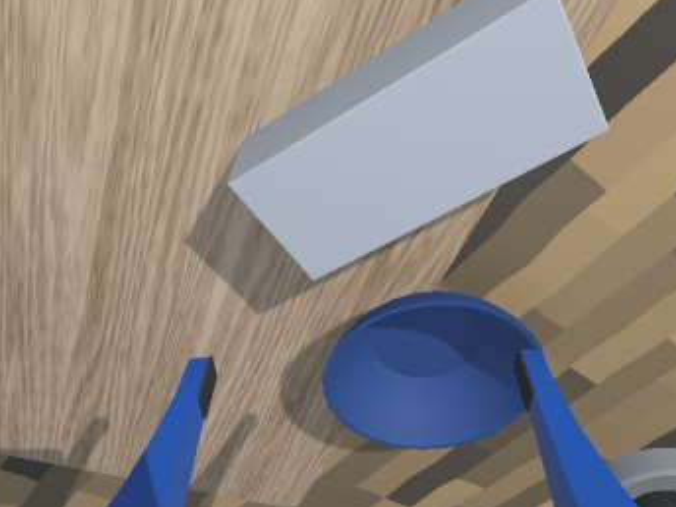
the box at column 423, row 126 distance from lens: 21 cm
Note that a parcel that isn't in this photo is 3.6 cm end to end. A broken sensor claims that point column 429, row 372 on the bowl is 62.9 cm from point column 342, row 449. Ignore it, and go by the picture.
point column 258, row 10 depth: 22.8 cm
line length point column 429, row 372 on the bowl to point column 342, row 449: 10.1 cm
